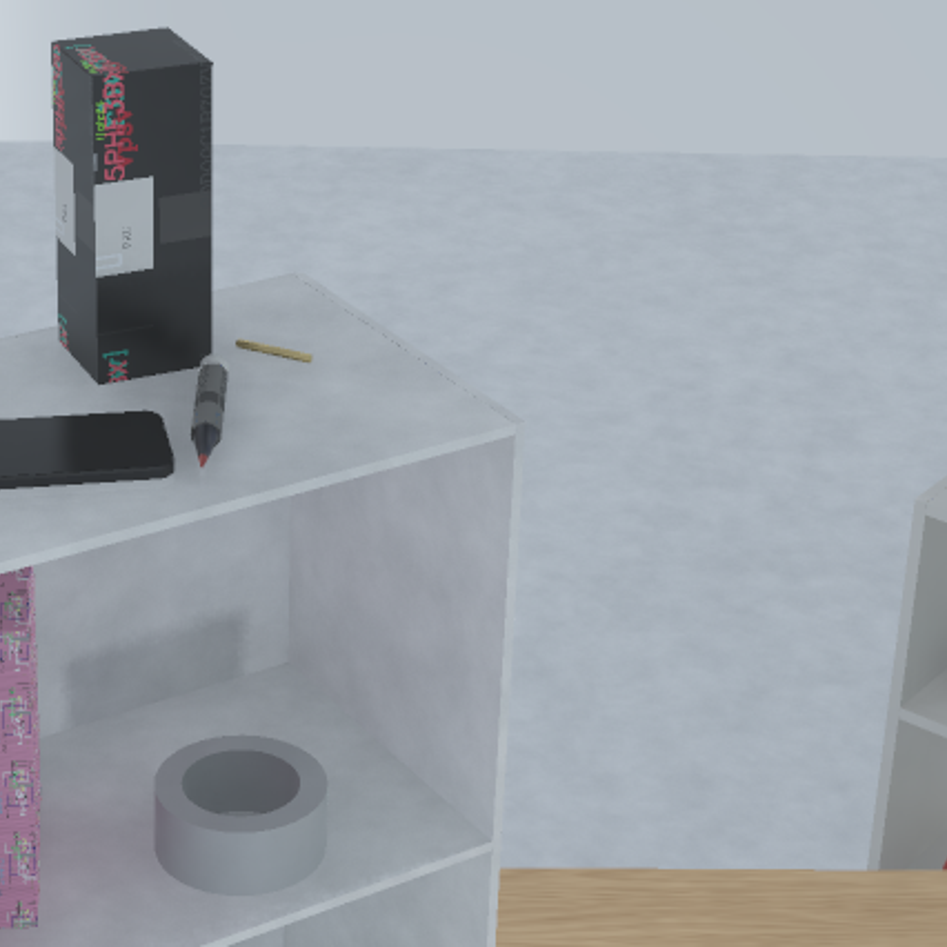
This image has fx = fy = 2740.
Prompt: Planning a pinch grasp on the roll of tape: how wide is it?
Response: 0.11 metres

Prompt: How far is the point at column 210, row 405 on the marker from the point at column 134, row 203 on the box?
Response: 0.13 metres

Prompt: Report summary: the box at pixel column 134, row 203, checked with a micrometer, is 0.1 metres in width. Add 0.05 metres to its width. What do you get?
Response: 0.15 metres

